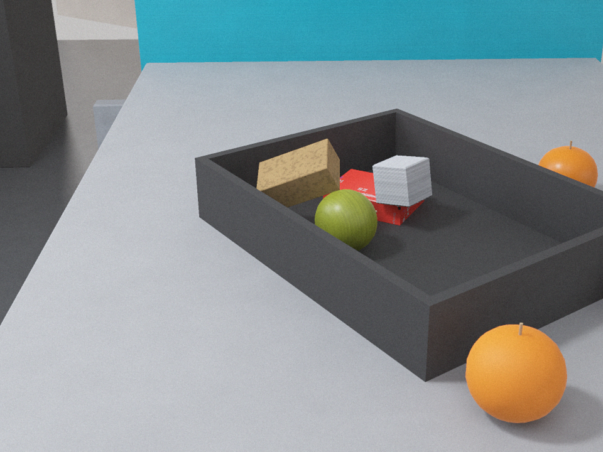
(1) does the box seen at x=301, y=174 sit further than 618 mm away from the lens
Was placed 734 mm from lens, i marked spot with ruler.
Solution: Yep
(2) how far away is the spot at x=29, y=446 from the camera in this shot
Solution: 536 mm.
